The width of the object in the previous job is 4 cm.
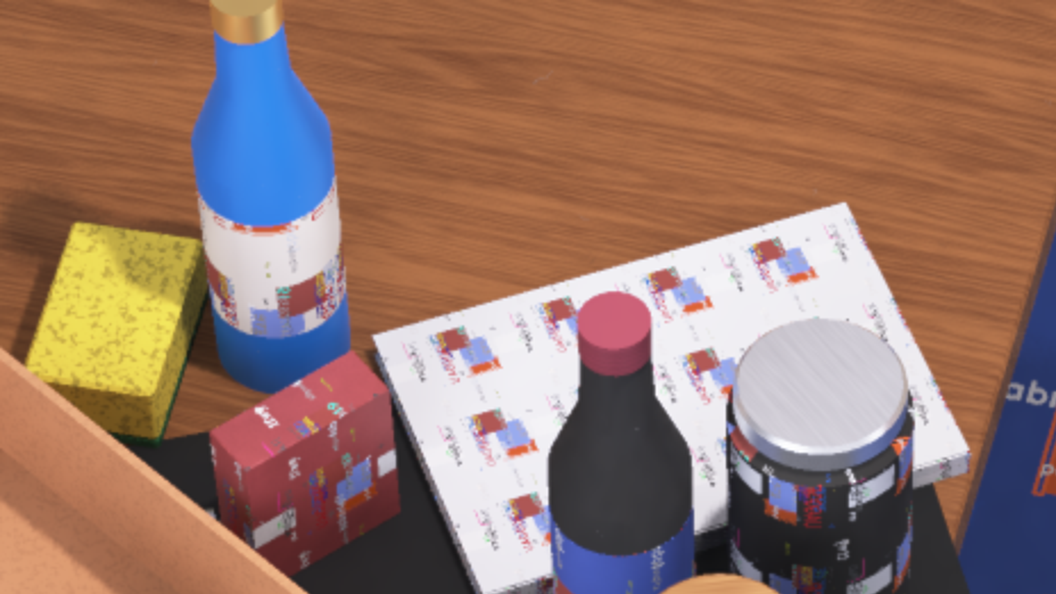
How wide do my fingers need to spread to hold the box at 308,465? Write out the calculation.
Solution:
Depth ≈ 241.1 cm
Edge pixels: (221, 519), (389, 423)
Size in the image = √((389 - 221)² + (519 - 423)²) = 193 px
Focal length ≈ 5600 px
Actual size = depth · size in the image / focal length = 241.1 · 193 / 5600 = 8.3 cm
